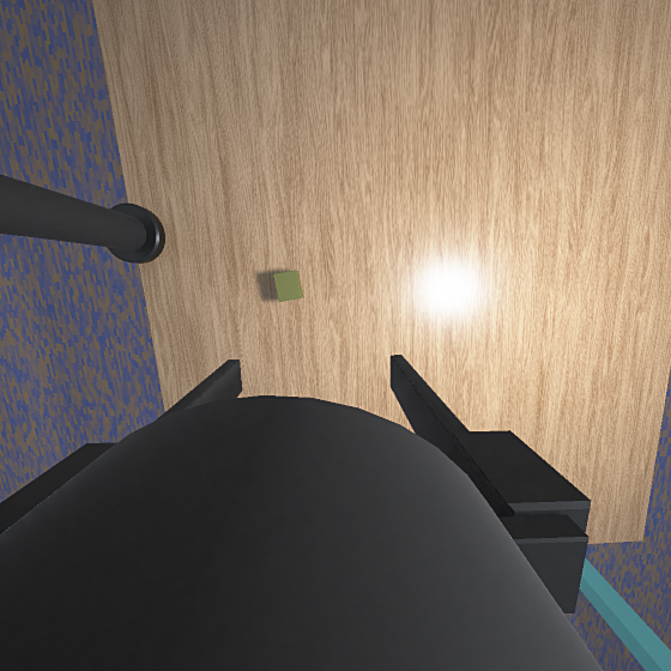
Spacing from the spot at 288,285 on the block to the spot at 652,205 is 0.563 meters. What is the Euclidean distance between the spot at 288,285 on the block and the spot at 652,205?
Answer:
0.563 meters.
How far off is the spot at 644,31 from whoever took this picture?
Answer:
Approx. 0.397 meters.
